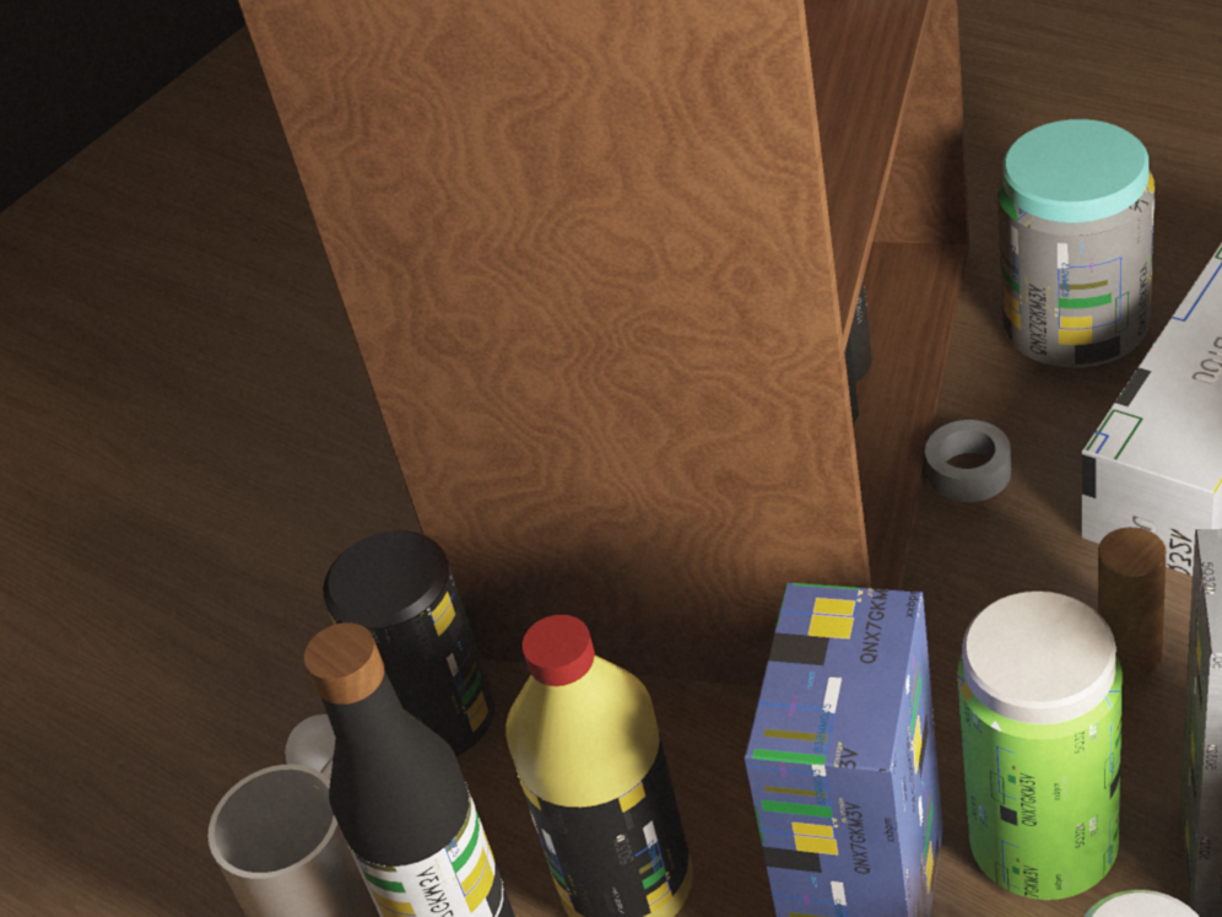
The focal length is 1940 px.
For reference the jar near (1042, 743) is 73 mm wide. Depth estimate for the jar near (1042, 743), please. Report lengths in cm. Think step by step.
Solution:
Actual size ≈ 7.3 cm, as given
Endpoints: (963, 745), (1119, 745)
Size in the image = 1119 − 963 = 156 px
Depth = focal length × actual size / size in the image = 1940 × 7.3 / 156 = 90.8 cm
